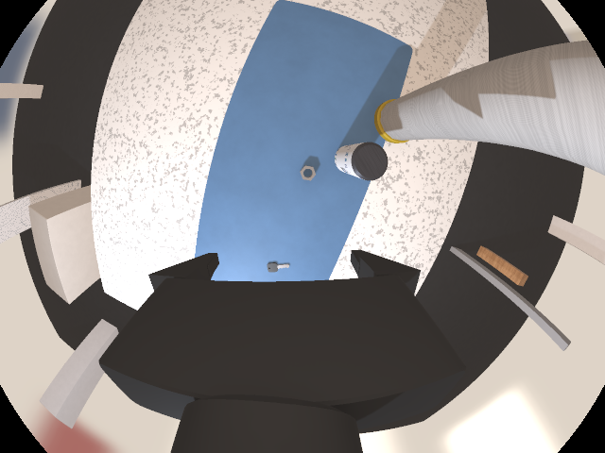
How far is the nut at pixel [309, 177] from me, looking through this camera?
0.385 m

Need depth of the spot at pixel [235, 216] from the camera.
0.419 m

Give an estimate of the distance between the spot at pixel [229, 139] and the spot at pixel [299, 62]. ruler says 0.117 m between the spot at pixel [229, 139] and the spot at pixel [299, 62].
0.117 m

